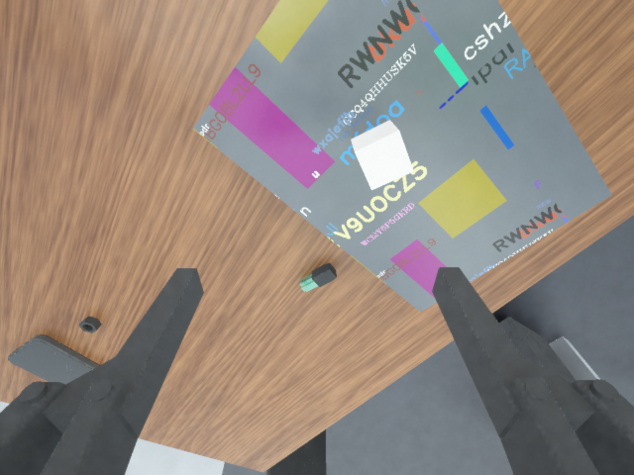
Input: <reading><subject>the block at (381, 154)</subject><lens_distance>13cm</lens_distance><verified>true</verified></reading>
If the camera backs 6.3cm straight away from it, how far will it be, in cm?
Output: 19.3cm
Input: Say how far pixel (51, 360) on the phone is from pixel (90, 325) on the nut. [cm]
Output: 7.5cm
